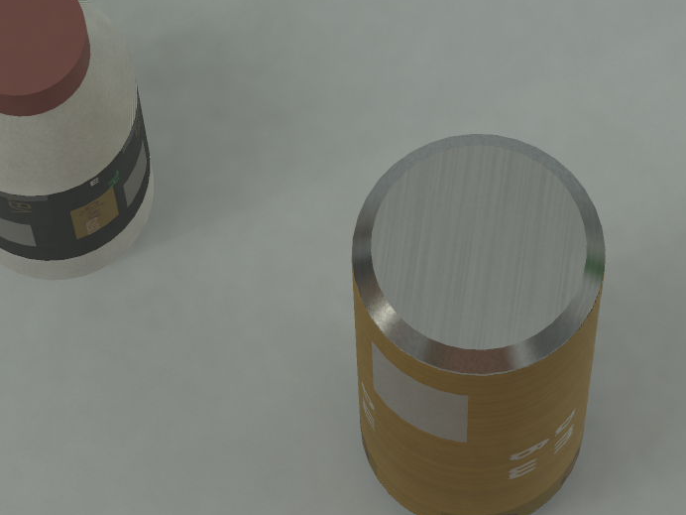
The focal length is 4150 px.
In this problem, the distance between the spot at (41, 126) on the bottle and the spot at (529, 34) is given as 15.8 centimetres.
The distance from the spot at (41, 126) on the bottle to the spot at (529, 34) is 15.8 centimetres.
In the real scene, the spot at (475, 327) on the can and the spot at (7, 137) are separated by 13.7 centimetres, point to point.
